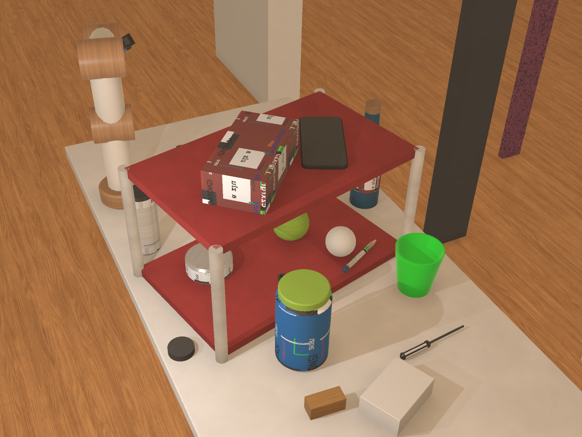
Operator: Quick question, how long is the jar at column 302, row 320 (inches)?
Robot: Approximately 6.5 inches
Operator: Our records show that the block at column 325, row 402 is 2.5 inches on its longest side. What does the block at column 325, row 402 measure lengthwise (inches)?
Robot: 2.5 inches
